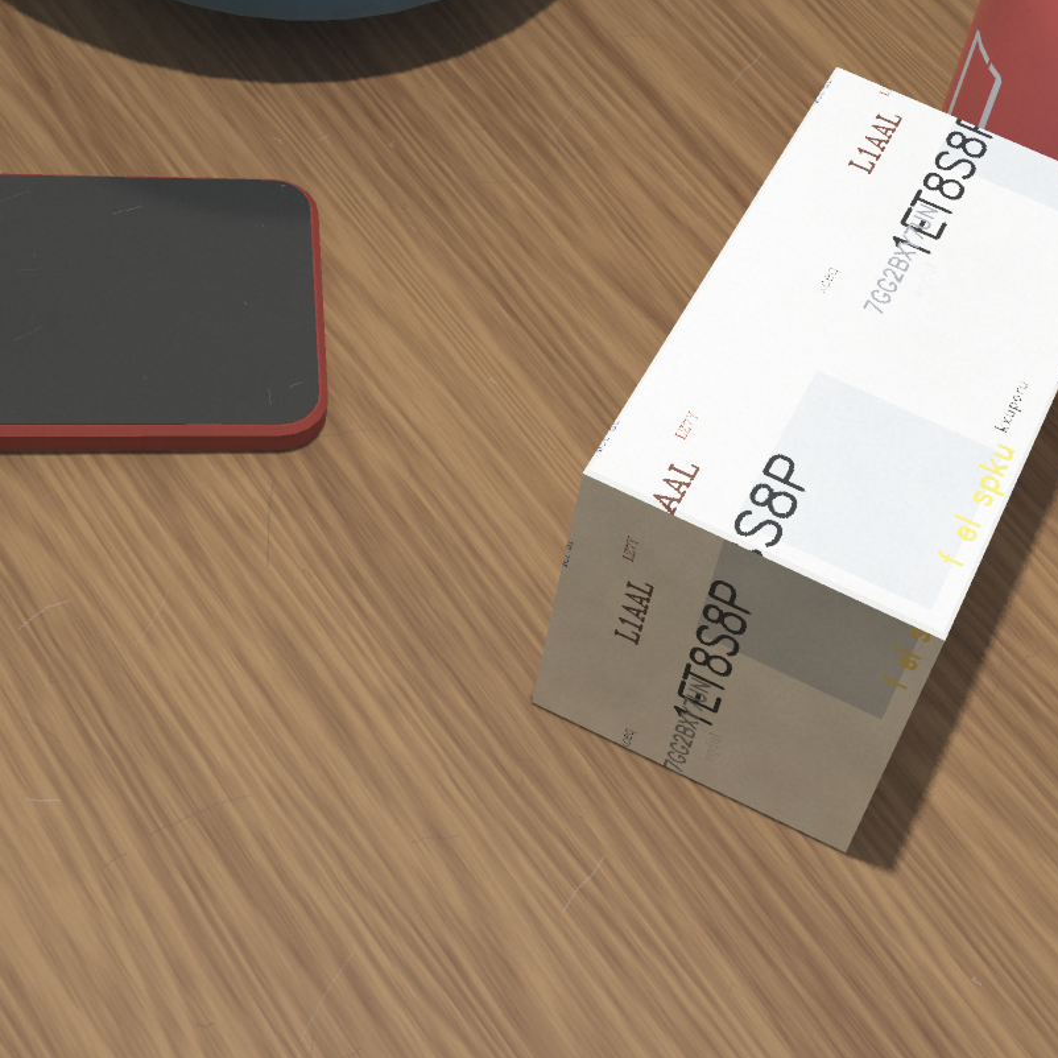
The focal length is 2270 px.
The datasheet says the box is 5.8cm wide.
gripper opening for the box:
5.8cm
